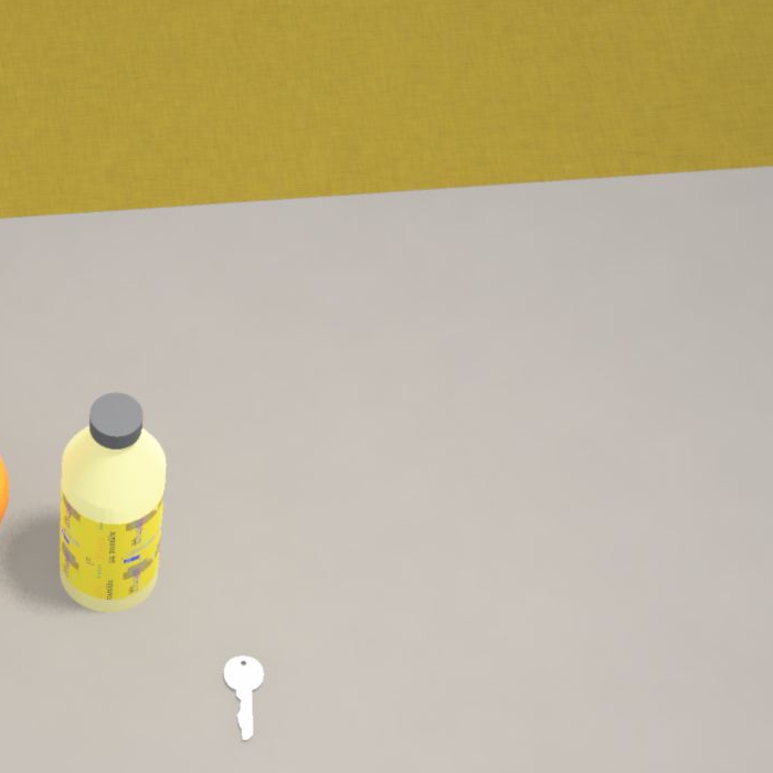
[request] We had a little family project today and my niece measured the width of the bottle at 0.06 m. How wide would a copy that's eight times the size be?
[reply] 0.48 m
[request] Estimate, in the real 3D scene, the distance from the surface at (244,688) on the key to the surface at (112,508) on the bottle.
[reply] 0.15 m
